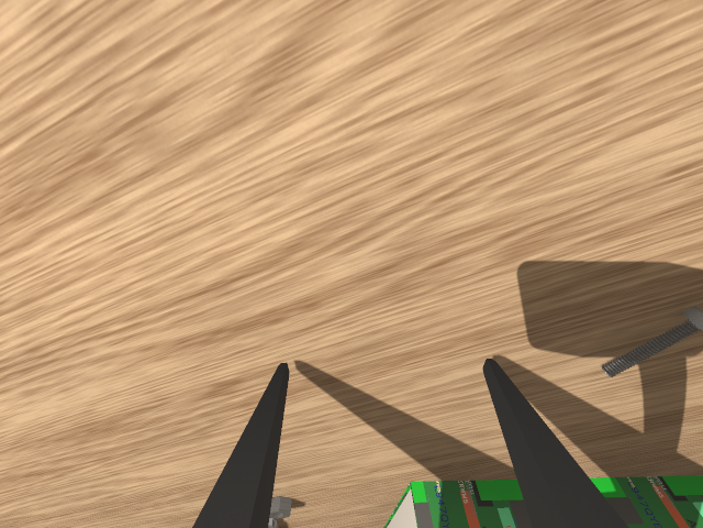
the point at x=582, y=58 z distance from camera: 6.1 cm
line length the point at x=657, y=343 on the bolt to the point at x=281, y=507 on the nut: 22.9 cm
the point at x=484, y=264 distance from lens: 9.3 cm
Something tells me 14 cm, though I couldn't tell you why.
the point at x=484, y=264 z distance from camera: 9.3 cm
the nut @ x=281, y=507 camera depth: 21.2 cm
